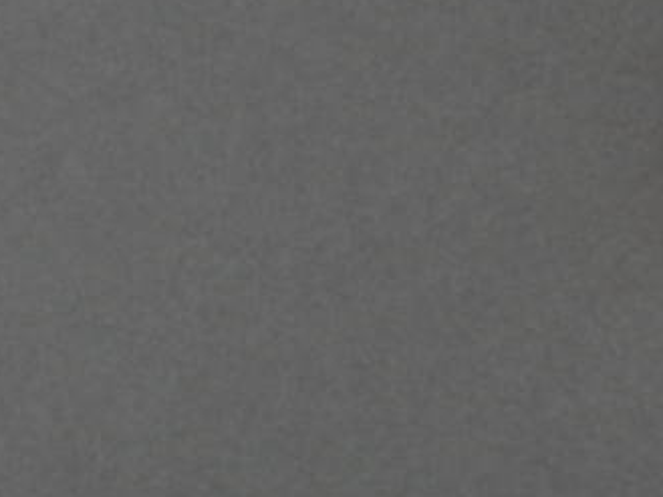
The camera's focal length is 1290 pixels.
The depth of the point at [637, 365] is 16 cm.
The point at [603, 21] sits 20.7 cm from the camera.
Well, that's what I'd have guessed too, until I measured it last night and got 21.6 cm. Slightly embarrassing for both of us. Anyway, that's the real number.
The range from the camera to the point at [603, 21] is 21.6 cm.
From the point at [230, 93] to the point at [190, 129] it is 1 cm.
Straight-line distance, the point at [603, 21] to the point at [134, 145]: 8.2 cm.
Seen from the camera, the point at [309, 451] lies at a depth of 15.8 cm.
